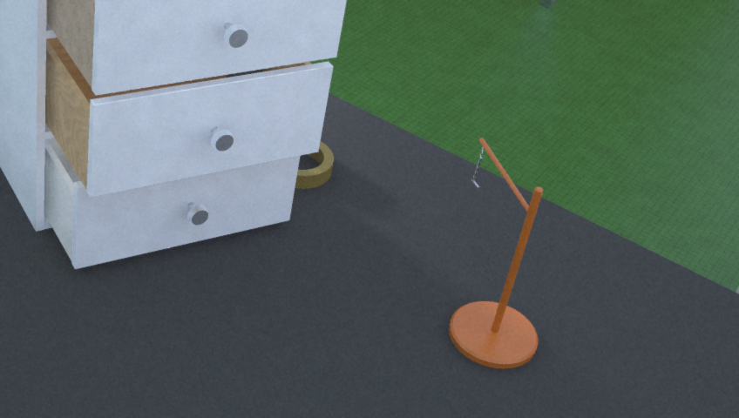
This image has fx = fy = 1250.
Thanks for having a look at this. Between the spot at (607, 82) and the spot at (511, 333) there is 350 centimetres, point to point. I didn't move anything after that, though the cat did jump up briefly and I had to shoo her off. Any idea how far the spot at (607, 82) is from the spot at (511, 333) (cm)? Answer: 350 centimetres
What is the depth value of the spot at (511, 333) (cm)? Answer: 223 centimetres
